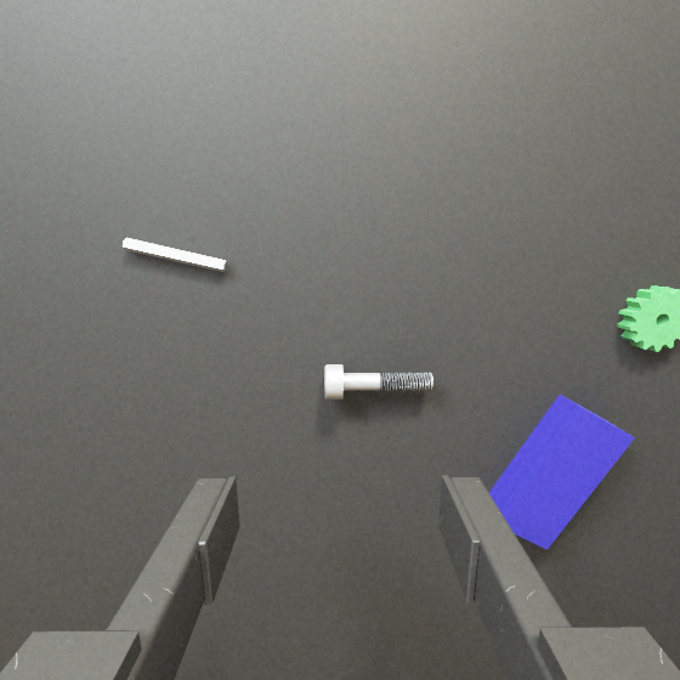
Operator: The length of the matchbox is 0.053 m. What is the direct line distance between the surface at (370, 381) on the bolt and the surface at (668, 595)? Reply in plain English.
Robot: It's about 0.265 m.
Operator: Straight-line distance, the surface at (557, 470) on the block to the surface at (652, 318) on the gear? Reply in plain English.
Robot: roughly 0.097 m
